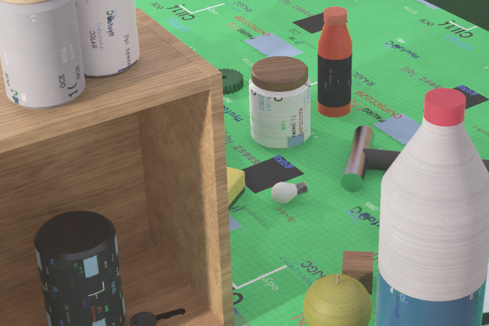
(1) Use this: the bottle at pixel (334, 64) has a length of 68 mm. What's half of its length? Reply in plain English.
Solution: That would be 34 mm.
